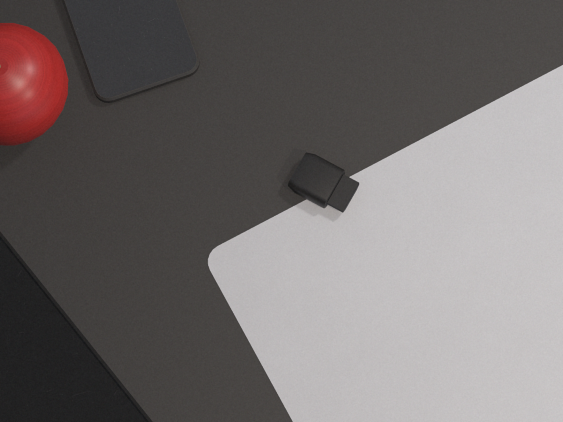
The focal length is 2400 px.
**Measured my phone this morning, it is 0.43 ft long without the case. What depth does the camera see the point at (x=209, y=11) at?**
5.5 ft, roughly.

